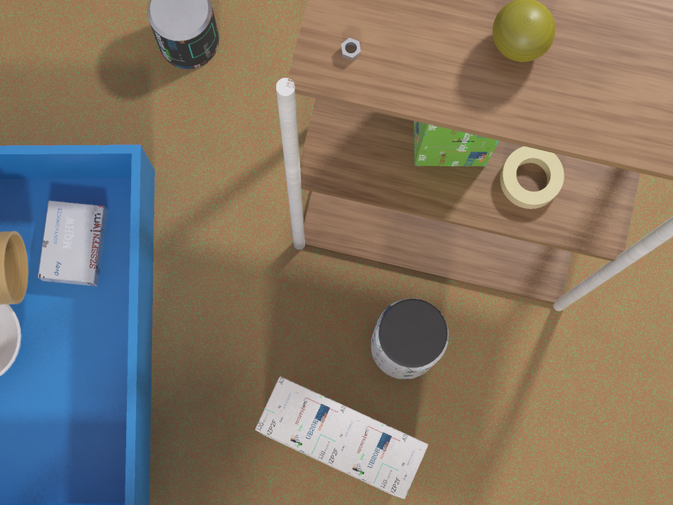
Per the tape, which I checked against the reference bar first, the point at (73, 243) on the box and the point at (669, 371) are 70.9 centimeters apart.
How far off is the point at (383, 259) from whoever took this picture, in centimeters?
147.9 cm
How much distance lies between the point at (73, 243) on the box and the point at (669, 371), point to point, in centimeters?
70.9 cm
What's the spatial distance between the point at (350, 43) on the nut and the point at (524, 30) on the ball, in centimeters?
12.1 cm
